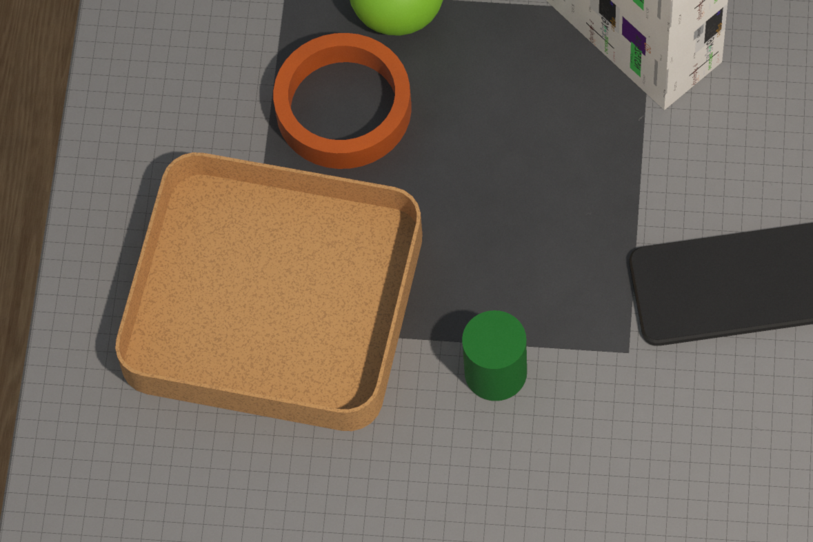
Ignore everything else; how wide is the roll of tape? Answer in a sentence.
It's about 0.3 feet across.
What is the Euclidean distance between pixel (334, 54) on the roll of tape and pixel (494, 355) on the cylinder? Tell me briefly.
About 0.9 feet apart.
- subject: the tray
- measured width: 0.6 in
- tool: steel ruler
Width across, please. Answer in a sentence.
It looks closer to 0.6 feet, so I'd double-check that 0.6 in.
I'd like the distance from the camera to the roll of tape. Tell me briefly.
Roughly 7.4 feet.
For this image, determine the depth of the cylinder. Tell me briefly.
6.9 feet.
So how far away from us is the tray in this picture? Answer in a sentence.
That's 7.2 feet.
